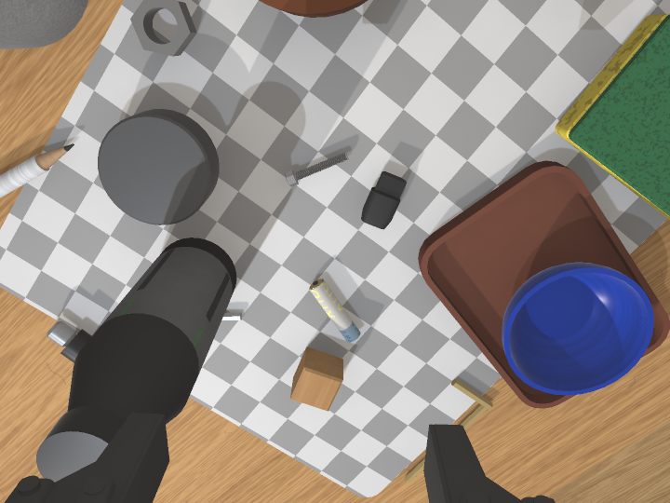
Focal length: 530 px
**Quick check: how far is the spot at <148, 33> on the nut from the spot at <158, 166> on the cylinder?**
65mm.

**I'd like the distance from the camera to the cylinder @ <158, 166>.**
277mm.

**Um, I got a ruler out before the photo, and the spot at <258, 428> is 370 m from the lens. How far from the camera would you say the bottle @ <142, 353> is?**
211mm.

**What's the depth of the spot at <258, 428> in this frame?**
About 370mm, going by the photo. Is 370 m a typo?

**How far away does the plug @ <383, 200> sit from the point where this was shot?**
294mm.

